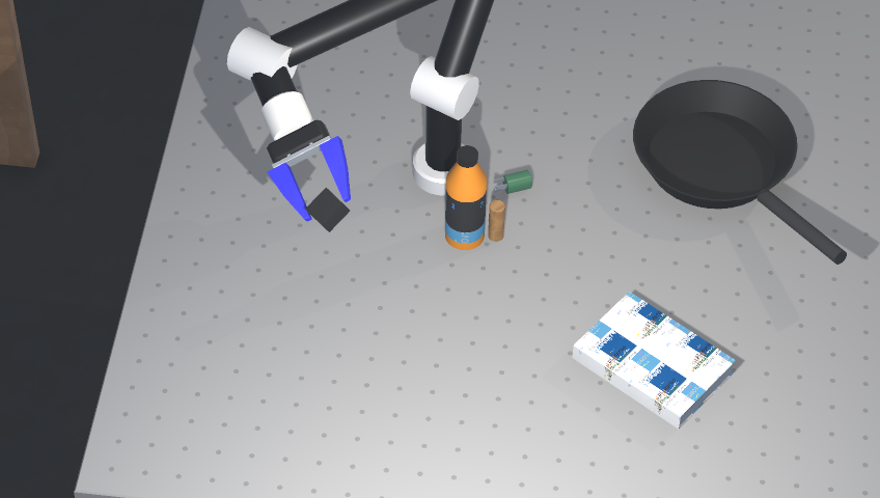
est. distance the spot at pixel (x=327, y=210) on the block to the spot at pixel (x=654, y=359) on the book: 49 centimetres
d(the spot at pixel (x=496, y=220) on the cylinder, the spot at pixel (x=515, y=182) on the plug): 10 centimetres
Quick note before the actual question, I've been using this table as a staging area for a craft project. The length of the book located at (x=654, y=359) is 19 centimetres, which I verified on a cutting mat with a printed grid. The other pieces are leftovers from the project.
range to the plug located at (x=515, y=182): 346 centimetres
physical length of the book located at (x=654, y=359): 19 centimetres
